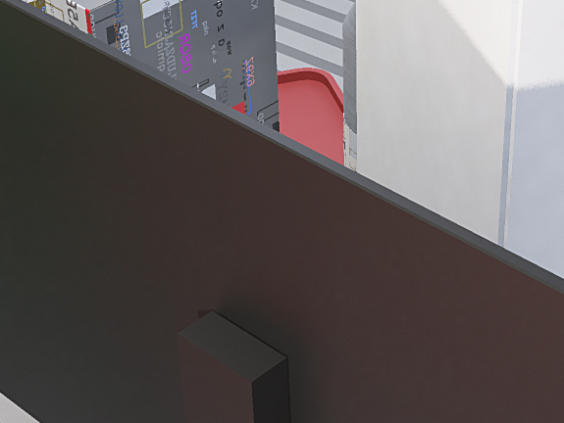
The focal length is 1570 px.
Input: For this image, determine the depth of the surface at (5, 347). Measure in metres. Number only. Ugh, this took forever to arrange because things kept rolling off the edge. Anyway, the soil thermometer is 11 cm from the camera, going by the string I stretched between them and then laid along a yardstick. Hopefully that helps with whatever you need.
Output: 1.04
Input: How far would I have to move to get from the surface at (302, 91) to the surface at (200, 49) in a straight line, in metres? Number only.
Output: 0.356
